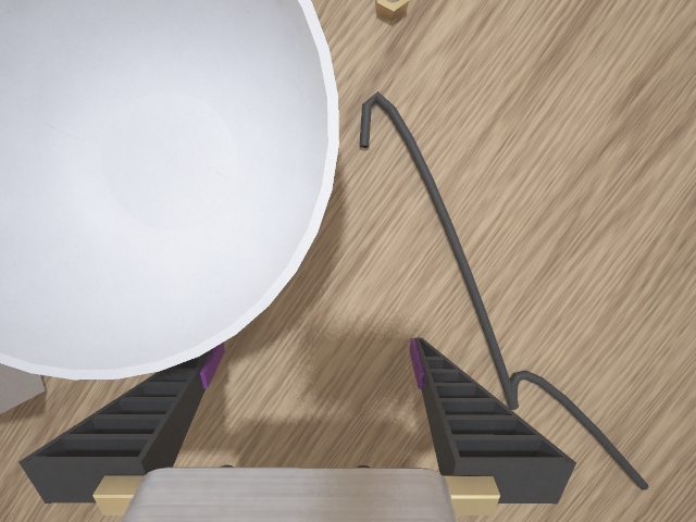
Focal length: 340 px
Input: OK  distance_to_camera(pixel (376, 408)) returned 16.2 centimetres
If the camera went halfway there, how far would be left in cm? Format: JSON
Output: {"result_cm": 8.1}
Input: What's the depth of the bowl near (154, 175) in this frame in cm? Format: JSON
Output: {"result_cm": 14.9}
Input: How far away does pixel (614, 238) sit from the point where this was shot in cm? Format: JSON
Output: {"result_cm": 15.5}
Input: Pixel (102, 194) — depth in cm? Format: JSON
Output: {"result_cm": 14.9}
